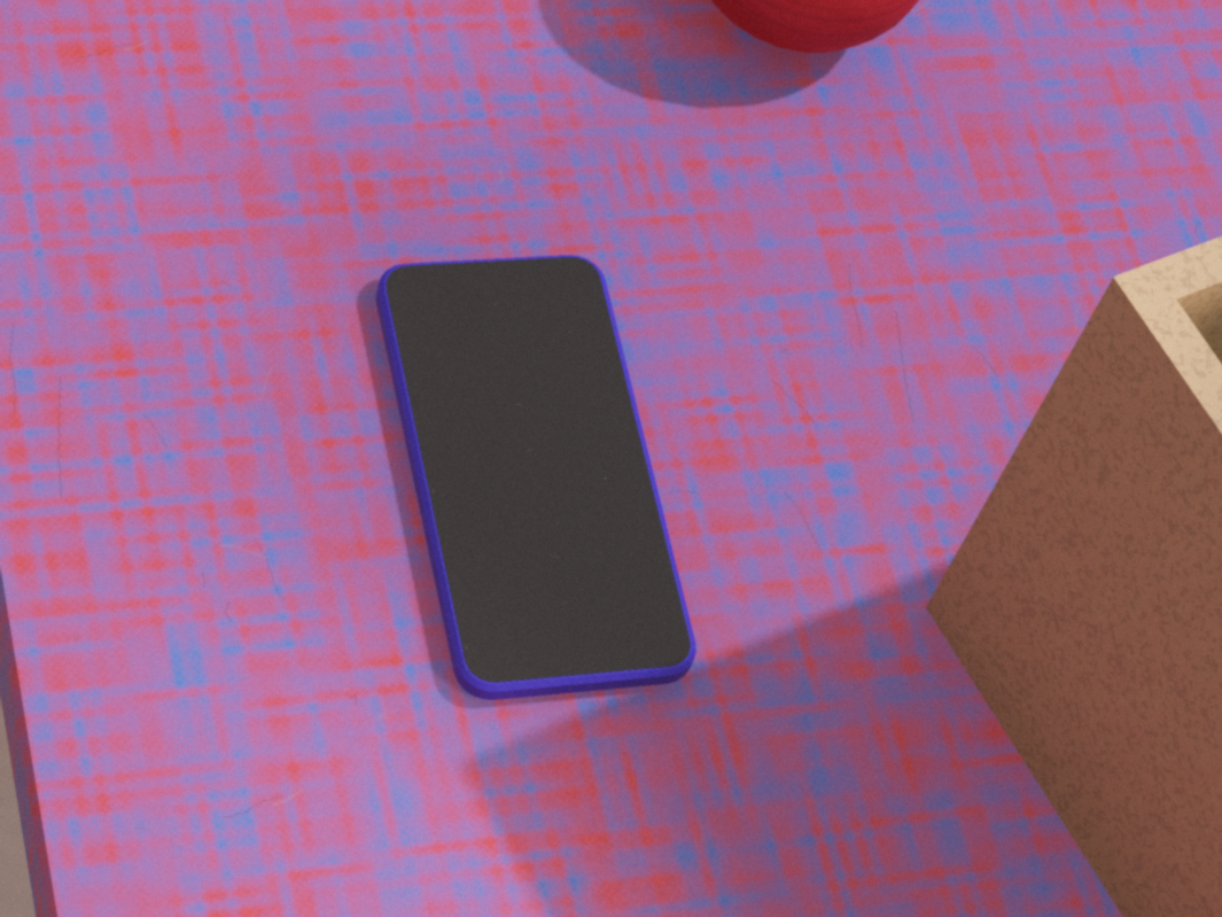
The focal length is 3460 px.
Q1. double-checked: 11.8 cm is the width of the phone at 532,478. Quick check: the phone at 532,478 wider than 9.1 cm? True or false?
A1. True

